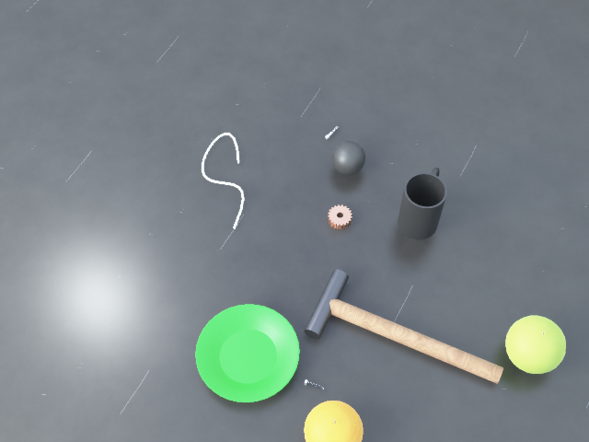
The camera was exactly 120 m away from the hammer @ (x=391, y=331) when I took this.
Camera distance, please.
About 116 cm, going by the photo. Is 120 m a typo?
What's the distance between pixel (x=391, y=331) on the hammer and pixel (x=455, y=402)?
13.6 cm
